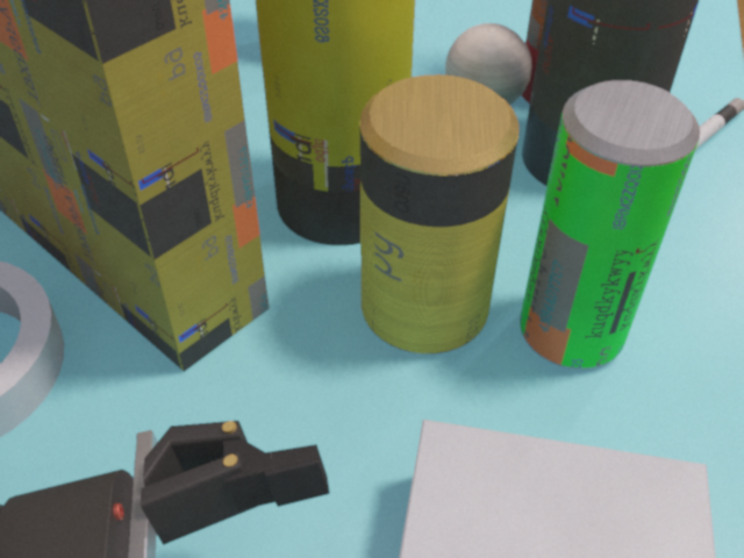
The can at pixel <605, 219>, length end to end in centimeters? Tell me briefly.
Around 13.7 cm, longest side.
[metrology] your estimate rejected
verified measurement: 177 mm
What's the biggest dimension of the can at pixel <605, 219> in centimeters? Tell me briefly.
It's 17.7 cm, as stated.
